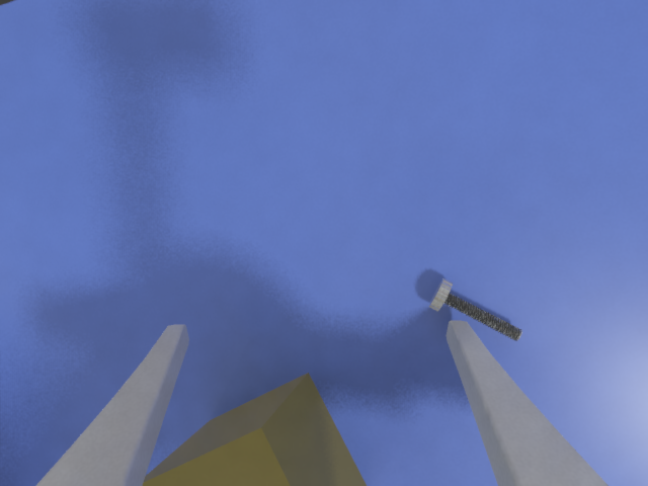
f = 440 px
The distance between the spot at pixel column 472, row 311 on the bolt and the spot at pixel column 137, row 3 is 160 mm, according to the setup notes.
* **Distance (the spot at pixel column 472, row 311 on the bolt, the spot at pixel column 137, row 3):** 160 mm
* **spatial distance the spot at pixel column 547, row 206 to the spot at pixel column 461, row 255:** 29 mm
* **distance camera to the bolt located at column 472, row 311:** 131 mm
